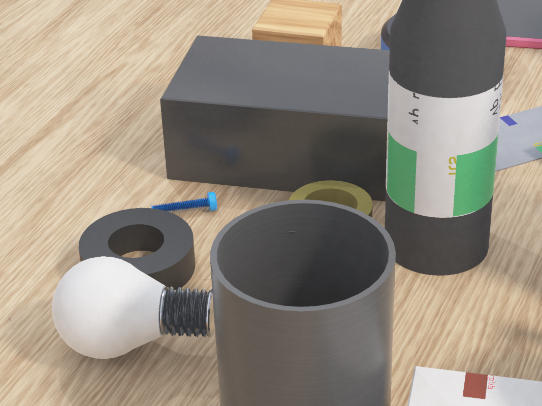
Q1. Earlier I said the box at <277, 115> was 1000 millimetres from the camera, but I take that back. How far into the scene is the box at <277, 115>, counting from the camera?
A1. 770 millimetres

